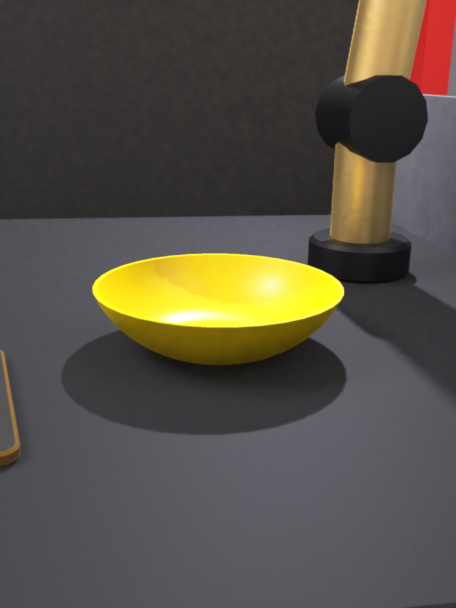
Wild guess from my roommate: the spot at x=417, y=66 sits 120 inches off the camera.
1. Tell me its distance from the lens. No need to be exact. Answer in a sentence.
The spot at x=417, y=66 is at a depth of 116 inches.
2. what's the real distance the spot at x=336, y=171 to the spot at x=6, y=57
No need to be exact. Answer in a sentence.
In the real scene, the spot at x=336, y=171 and the spot at x=6, y=57 are separated by 20 inches, point to point.
